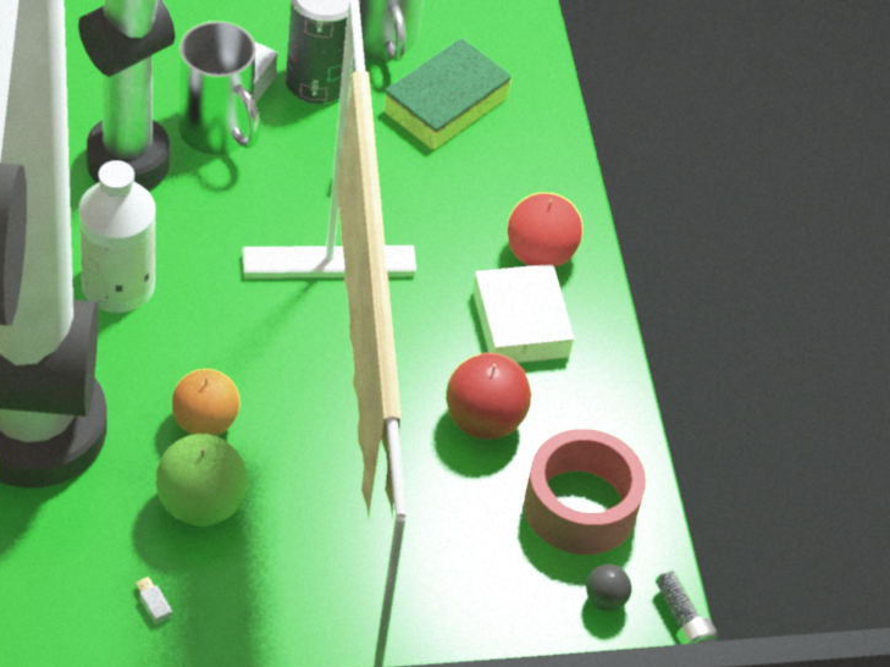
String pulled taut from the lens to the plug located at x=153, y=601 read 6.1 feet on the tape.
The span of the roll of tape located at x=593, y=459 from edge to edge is 0.3 feet.
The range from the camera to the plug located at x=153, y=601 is 6.1 feet.
